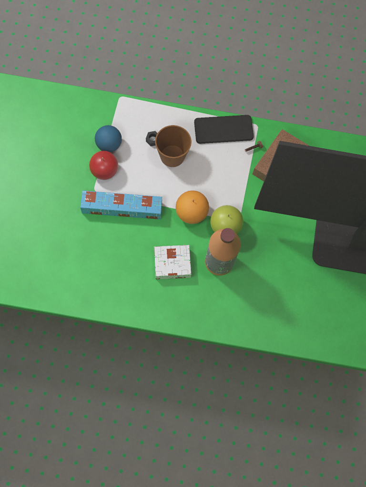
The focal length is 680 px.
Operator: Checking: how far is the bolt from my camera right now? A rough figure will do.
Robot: 171 cm
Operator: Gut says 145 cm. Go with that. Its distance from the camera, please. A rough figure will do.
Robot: 171 cm
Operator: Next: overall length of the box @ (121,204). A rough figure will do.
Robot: 19 cm
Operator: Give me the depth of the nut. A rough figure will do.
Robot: 171 cm
